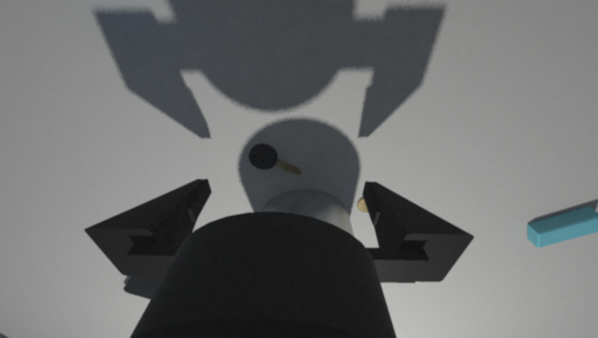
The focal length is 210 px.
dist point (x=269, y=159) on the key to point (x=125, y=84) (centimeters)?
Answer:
10.5
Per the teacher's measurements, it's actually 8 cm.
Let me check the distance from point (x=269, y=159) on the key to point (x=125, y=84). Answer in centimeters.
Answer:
8
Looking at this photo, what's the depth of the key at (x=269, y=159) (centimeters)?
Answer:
12.7
